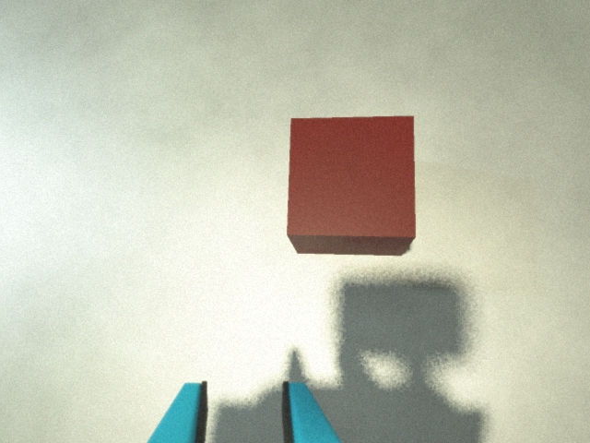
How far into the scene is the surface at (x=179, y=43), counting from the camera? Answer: ~26.6 centimeters
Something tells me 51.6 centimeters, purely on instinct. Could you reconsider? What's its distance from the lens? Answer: ~26.6 centimeters
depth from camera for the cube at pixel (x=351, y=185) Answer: ~19.2 centimeters
